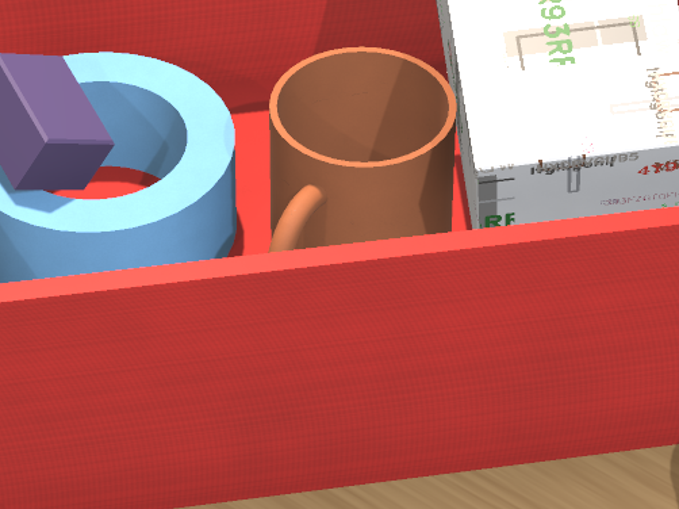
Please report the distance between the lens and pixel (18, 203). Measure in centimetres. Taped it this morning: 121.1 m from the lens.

That 121.1 m doesn't fit this picture. I'd estimate 121.1 centimetres.

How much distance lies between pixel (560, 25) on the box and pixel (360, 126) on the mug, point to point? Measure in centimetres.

About 12.5 centimetres.

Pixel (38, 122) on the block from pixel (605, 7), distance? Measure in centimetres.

About 23.4 centimetres.

